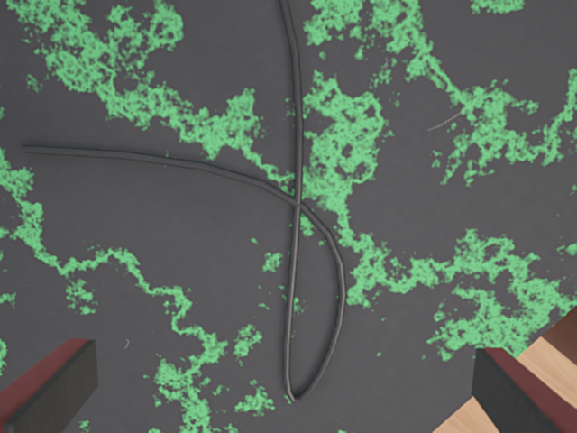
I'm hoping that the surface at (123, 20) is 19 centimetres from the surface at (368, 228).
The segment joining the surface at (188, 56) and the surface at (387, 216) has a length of 12.1 centimetres.
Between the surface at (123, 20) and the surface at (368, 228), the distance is 15.1 centimetres.
